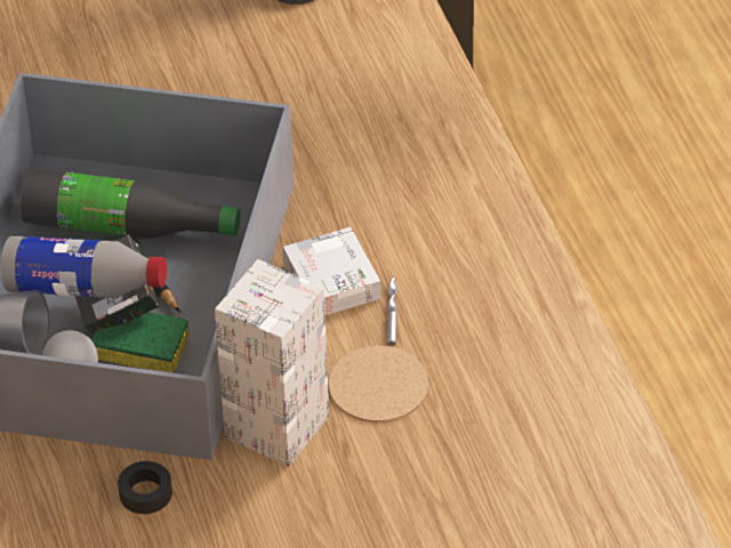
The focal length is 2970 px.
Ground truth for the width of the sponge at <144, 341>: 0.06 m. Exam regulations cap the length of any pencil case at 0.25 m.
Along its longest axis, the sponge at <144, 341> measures 0.09 m.
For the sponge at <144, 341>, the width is 0.06 m.
